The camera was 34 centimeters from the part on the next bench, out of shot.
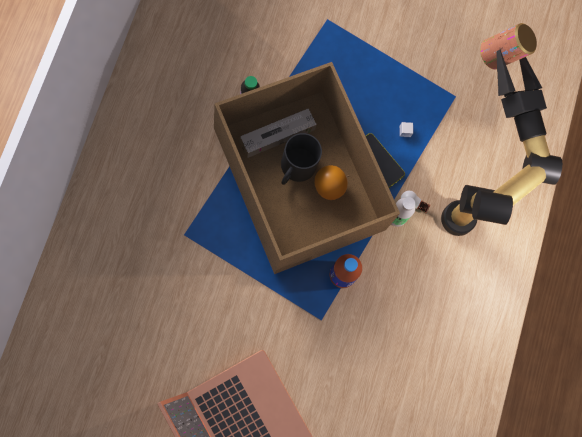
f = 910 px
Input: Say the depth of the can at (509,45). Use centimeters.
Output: about 204 centimeters
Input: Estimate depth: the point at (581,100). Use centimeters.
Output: about 329 centimeters
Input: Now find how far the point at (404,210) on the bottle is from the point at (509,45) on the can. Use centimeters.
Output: about 45 centimeters
